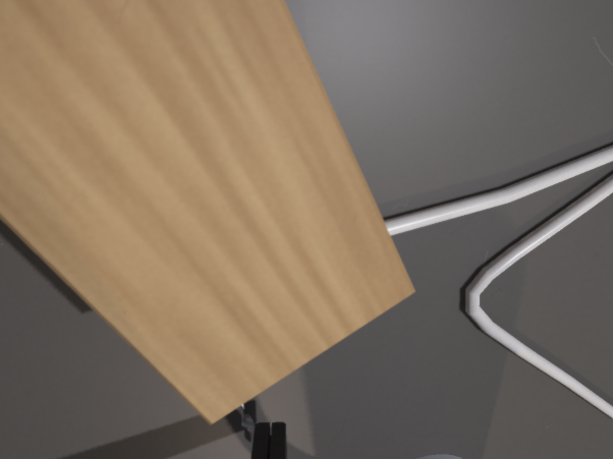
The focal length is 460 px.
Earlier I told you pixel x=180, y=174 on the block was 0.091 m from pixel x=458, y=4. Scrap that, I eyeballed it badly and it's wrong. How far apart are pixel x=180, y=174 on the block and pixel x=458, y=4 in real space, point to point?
Straight line: 0.085 m.

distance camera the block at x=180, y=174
Its depth is about 0.056 m.

